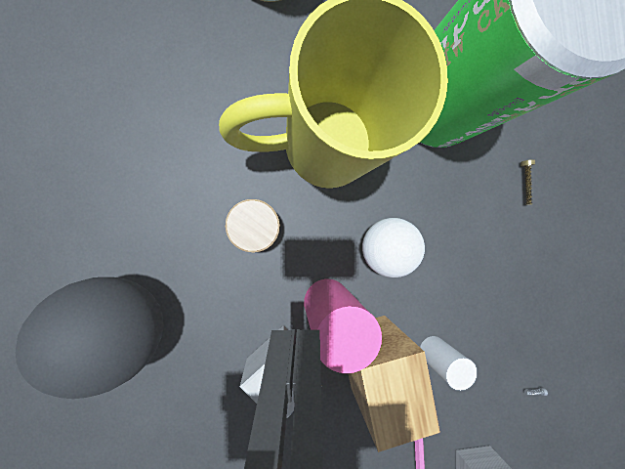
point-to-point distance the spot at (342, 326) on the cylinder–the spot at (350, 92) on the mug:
151 mm
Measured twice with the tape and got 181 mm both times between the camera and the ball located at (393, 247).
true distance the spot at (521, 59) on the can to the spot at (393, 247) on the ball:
115 mm
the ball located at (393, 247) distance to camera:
181 mm
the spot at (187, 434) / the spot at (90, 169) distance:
222 mm
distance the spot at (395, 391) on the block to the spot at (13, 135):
319 mm
